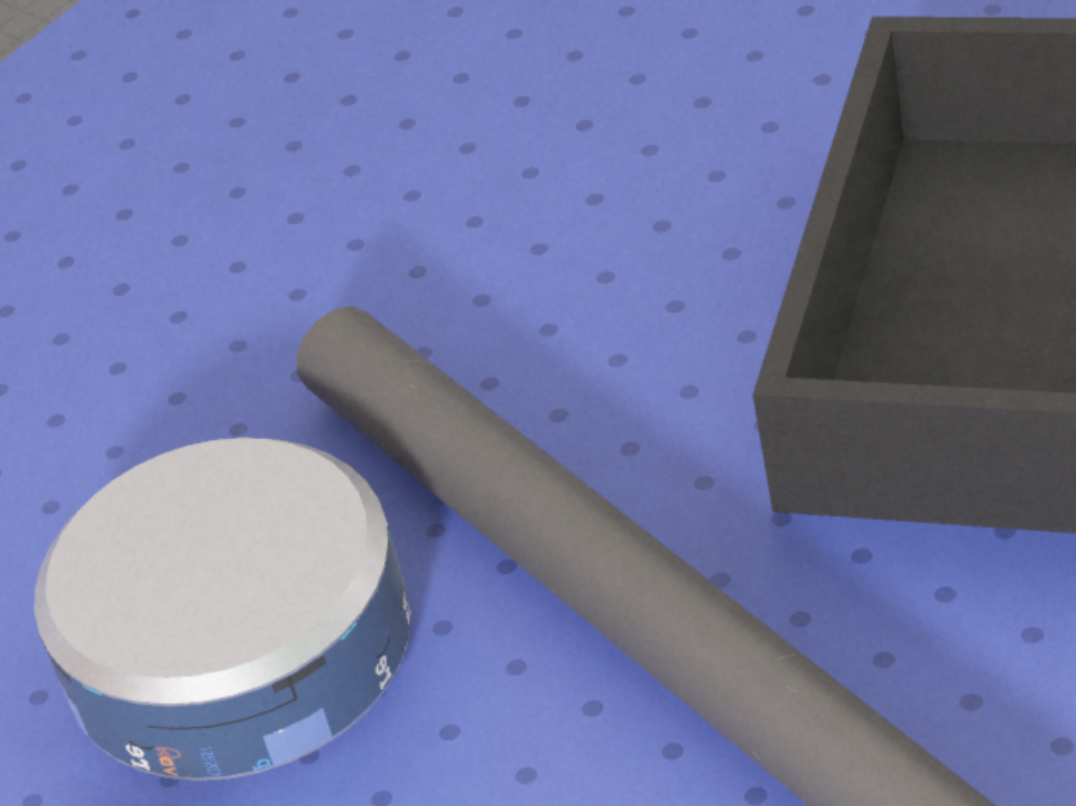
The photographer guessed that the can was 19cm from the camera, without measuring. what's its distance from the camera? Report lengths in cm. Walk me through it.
True span ≈ 8.2 cm
Endpoints: (53, 665), (394, 552)
Apparent span = √((394 - 53)² + (665 - 552)²) = 359 px
Focal length ≈ 3030 px
Depth = focal length · true span / apparent span = 3030 · 8.2 / 359 = 69.2 cm
